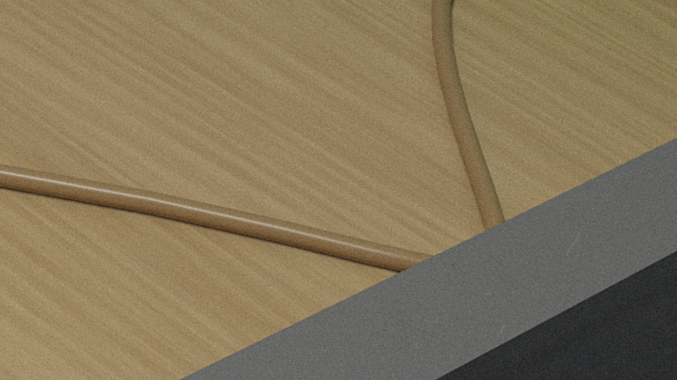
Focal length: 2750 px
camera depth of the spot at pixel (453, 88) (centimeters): 72.5
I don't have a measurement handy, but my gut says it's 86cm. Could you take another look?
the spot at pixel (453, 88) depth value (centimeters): 72.5
